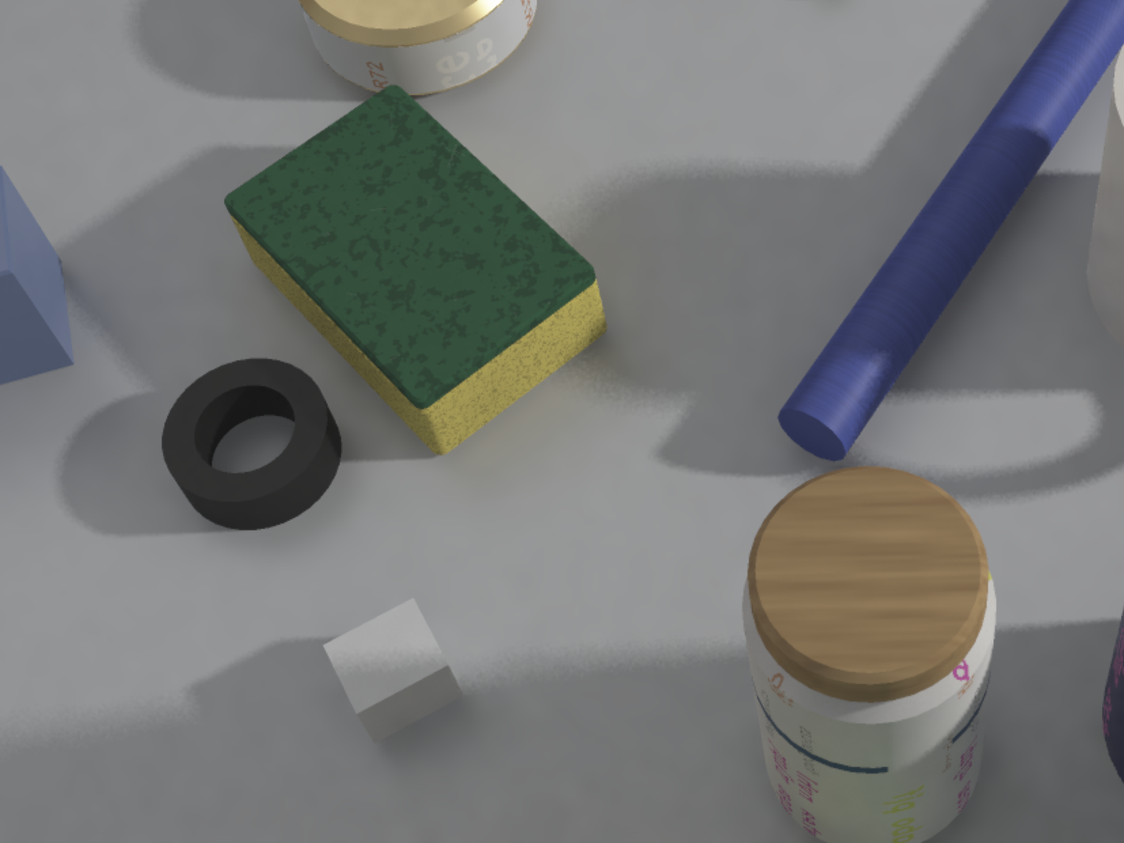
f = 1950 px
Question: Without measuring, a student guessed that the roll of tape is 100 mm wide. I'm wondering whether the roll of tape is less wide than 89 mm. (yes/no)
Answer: yes

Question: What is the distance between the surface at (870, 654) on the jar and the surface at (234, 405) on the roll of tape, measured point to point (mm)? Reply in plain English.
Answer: The distance is about 271 mm.

